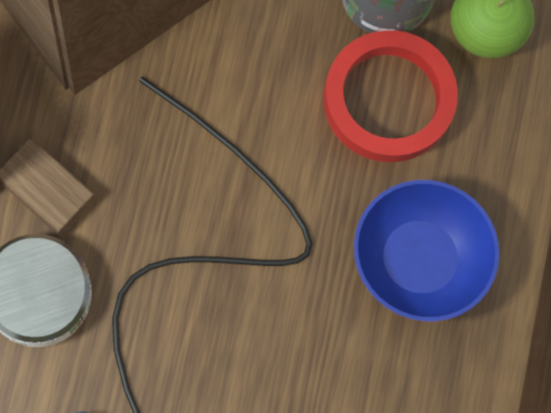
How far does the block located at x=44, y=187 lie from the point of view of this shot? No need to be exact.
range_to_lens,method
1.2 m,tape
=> 1.2 m
